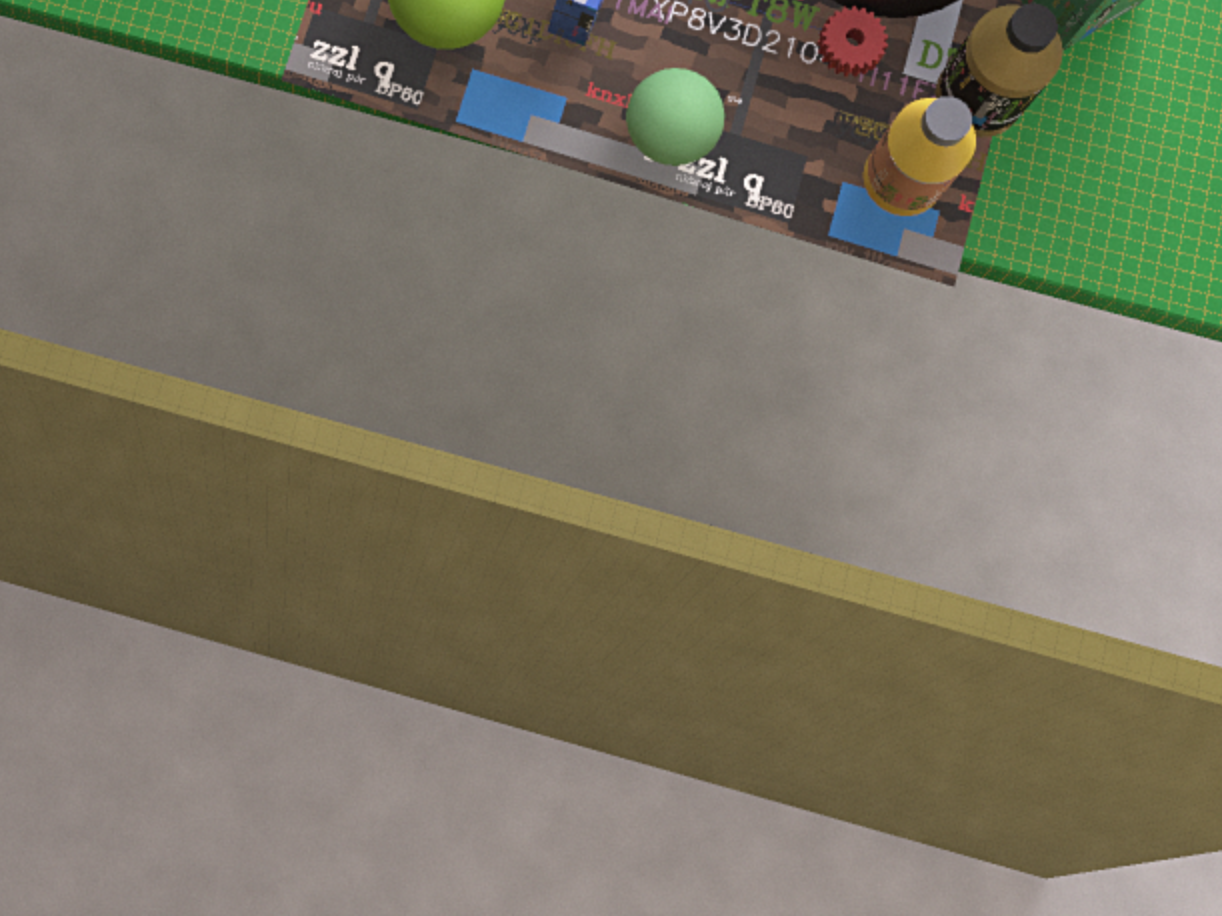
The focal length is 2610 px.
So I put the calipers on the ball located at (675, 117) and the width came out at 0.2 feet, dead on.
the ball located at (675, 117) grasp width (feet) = 0.2
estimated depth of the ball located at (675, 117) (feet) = 5.5
